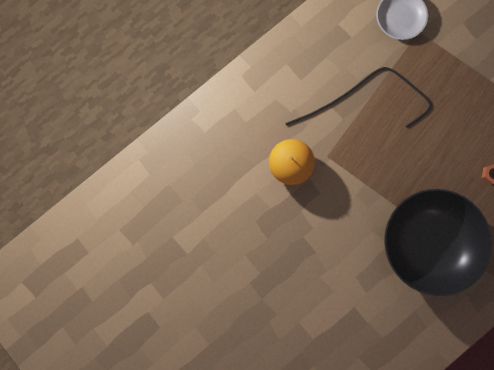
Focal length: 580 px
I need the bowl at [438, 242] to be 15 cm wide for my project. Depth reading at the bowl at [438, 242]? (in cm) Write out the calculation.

Actual span ≈ 17.7 cm
Edge pixels: (389, 218), (486, 266)
Span in the image = √((486 − 389)² + (266 − 218)²) = 108 px
Distance from the camera = focal length × actual span ÷ span in the image = 580 × 17.7 ÷ 108 = 95.1 cm
